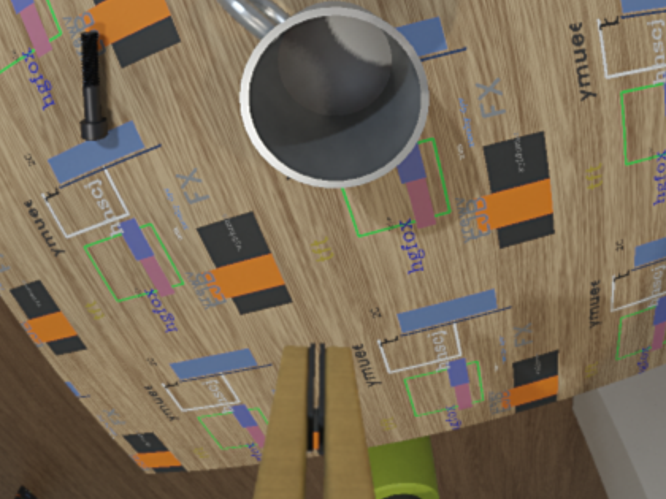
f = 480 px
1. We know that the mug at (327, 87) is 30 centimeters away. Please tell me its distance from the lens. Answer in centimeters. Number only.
30
